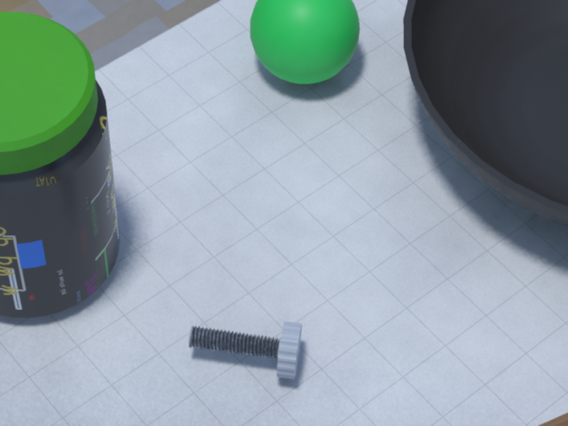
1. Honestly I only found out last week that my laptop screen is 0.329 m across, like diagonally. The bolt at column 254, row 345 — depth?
About 0.506 m from the camera.
